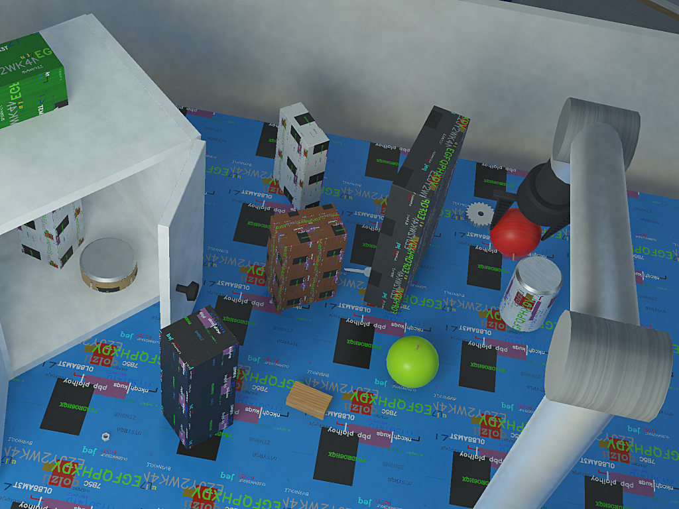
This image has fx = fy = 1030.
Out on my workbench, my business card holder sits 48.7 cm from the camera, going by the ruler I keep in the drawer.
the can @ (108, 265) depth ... 155.2 cm
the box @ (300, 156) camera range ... 163.3 cm
